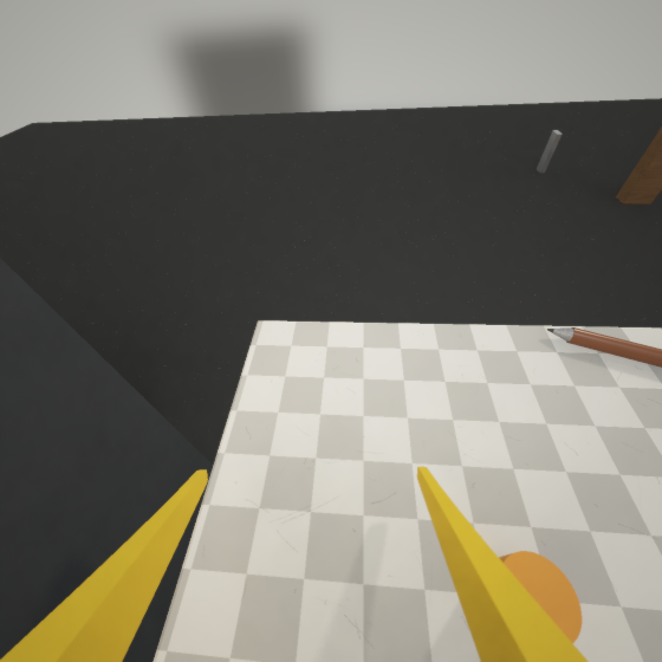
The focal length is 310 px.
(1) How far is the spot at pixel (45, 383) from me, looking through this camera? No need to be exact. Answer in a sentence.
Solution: The depth is 27 cm.
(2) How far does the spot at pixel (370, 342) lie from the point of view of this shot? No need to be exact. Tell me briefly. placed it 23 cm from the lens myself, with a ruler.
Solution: 23 cm, going by the figure you gave.
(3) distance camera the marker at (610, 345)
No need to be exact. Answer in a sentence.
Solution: The depth is 21 cm.
